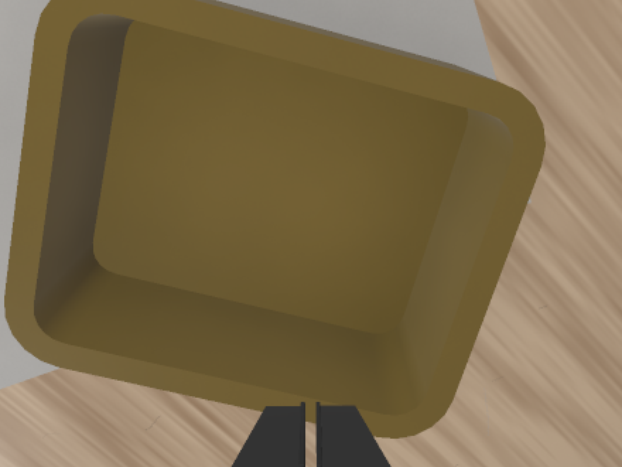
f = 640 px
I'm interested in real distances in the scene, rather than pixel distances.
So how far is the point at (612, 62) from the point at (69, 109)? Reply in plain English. Roughly 15.9cm in a straight line.
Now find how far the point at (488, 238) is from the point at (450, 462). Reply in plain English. It comes to 12cm.
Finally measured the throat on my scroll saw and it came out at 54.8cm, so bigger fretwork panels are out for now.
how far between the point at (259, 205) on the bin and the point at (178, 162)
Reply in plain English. Roughly 2.9cm.
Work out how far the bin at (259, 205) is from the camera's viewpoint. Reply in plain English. The camera is 21cm from the bin at (259, 205).
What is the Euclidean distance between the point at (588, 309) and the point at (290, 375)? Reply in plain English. roughly 11.1cm
